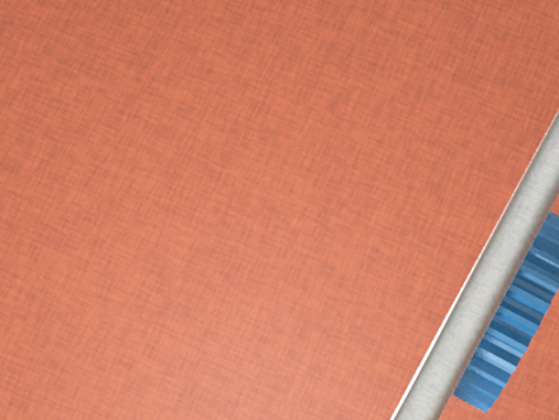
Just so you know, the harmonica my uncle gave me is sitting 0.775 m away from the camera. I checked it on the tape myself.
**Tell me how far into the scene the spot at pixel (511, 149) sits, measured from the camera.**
Around 0.748 m

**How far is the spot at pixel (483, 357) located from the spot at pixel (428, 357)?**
Around 0.026 m

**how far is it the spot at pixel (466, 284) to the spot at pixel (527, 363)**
Around 0.437 m

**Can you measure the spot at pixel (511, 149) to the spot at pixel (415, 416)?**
Around 0.478 m

